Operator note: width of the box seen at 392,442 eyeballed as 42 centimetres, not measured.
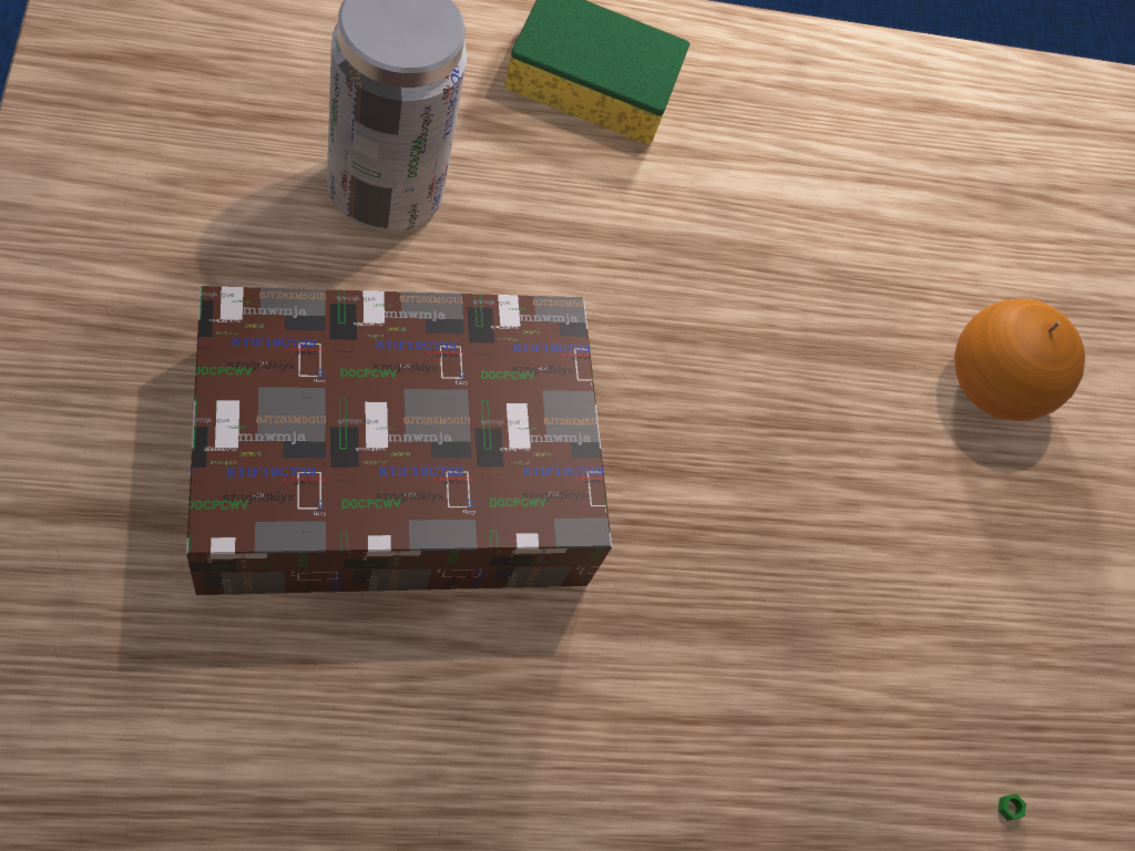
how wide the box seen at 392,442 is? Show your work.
Distance: about 63.5 cm
Edges: (192, 440), (599, 440)
Apparent size = 599 - 192 = 407 px
Focal length: about 1200 px
True size = distance * apparent size / focal length = 63.5 * 407 / 1200 = 21.5 cm
